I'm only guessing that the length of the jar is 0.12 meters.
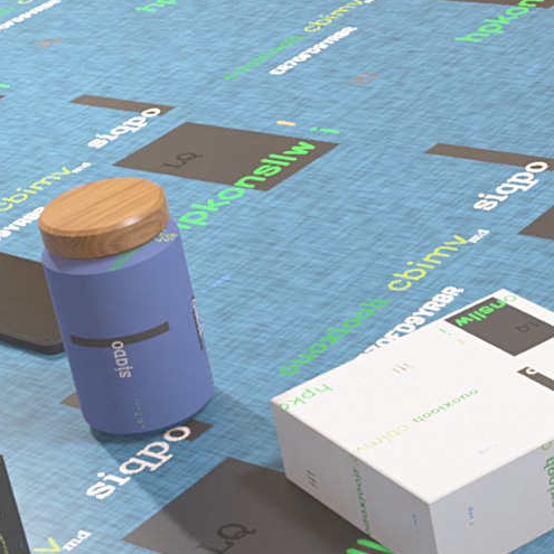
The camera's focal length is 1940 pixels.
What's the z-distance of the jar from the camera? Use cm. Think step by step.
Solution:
Actual span ~ 12.2 cm
Edges: (94, 181), (157, 433)
Span in pixels = sqrt((157 - 94)**2 + (433 - 181)**2) = 260 px
Depth = focal length * actual span / span in pixels = 1940 * 12.2 / 260 = 91.0 cm
